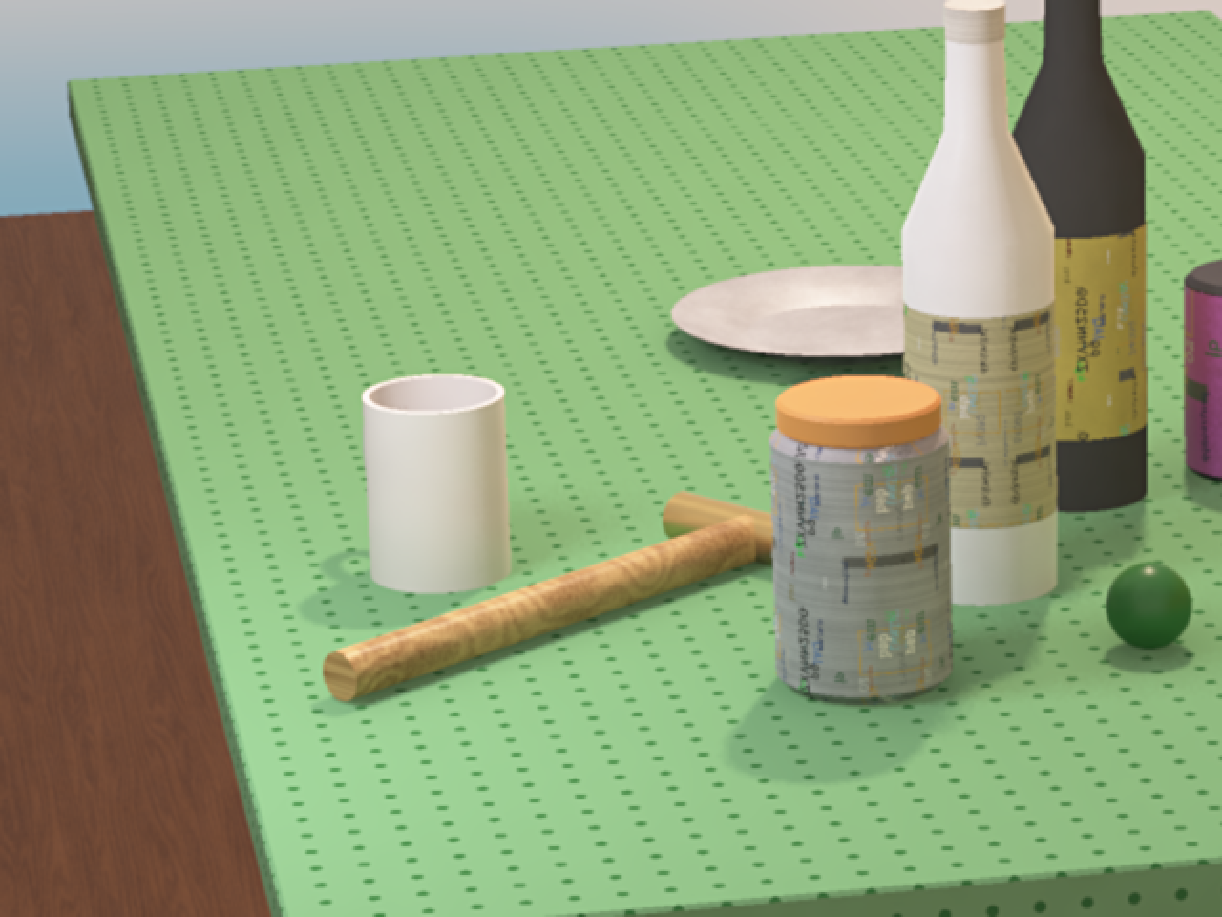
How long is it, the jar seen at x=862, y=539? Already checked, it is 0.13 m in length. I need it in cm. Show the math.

Actual size = 13.0 cm (as stated)
There's nothing to calculate: the length is 13.0 cm.
